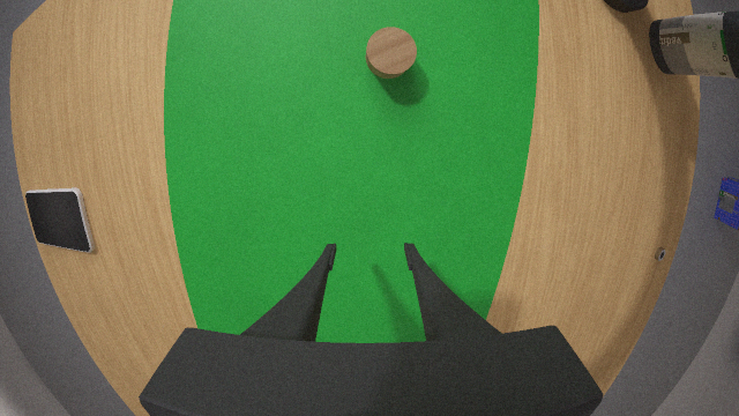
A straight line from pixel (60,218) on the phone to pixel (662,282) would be 80.4 cm long.
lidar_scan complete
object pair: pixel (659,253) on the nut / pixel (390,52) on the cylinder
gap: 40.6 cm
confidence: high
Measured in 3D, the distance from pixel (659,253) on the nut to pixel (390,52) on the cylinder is 40.6 cm.
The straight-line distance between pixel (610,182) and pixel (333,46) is 27.8 cm.
